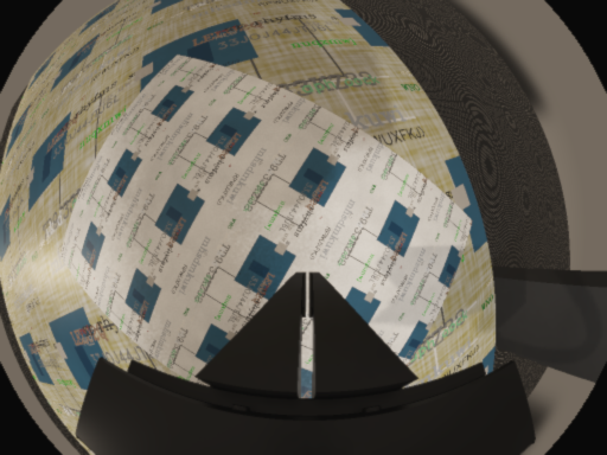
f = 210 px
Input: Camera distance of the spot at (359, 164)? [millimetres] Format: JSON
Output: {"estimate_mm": 123}
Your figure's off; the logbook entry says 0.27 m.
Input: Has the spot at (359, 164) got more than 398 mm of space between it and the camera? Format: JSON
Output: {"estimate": false}
